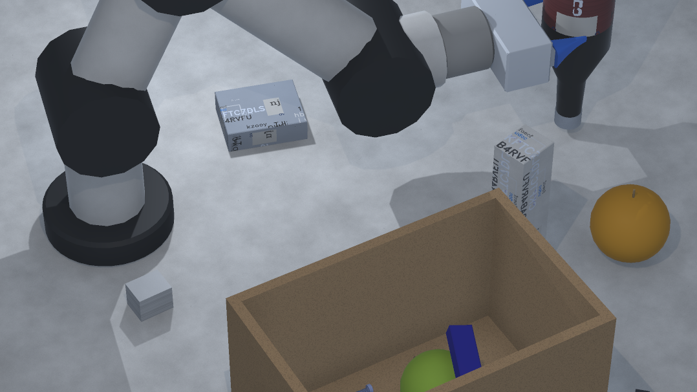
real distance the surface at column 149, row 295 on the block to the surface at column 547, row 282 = 42 centimeters.
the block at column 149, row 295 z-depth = 221 centimeters.
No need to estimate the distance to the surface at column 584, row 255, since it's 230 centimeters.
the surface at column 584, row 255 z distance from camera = 230 centimeters.
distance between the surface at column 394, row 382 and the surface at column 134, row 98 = 38 centimeters.
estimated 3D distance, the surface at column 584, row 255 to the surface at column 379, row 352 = 27 centimeters.
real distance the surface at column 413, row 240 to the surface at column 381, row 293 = 7 centimeters.
